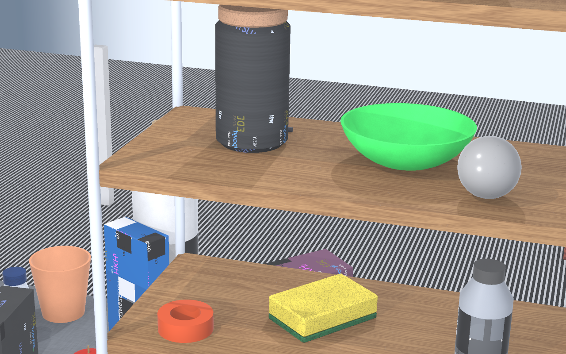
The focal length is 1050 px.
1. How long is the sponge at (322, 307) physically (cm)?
10.8 centimeters
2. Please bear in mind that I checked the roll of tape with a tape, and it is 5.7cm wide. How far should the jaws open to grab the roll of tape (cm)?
5.7 centimeters
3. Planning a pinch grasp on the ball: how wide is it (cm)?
5.6 centimeters
